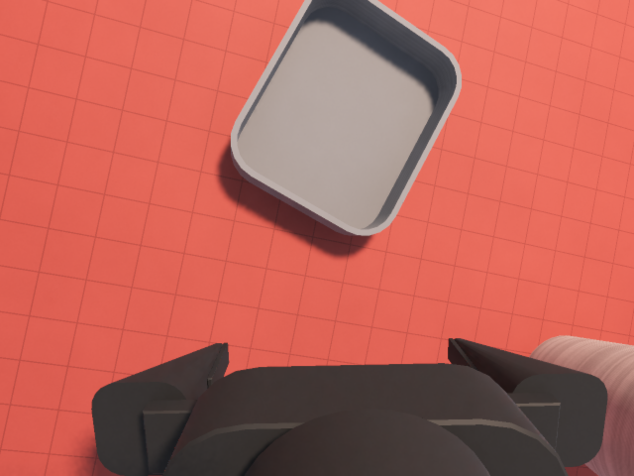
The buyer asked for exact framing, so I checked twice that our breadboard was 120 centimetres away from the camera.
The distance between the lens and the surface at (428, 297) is 23.2 centimetres.
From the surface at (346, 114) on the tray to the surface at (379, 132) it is 2.1 centimetres.
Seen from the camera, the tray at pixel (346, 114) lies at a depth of 21.8 centimetres.
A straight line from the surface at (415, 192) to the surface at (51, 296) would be 19.1 centimetres long.
